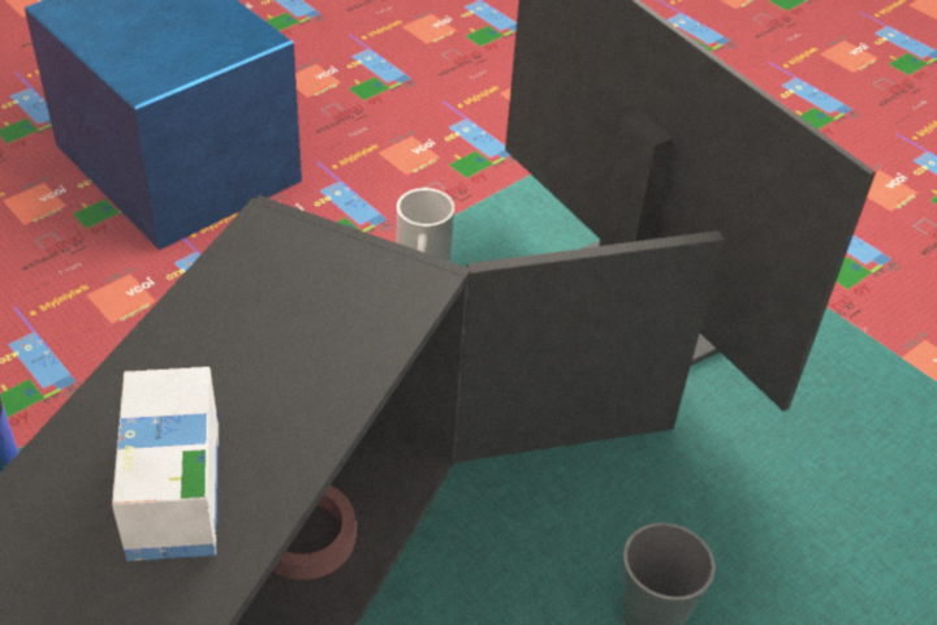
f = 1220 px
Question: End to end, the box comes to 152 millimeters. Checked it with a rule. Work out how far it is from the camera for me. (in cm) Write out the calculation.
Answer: True size = 15.2 cm (from the question)
Edge pixels: (163, 558), (166, 371)
Size in pixels = sqrt((166 - 163)^2 + (558 - 371)^2) = 187 px
Depth = focal length * true size / size in pixels = 1220 * 15.2 / 187 = 99.2 cm
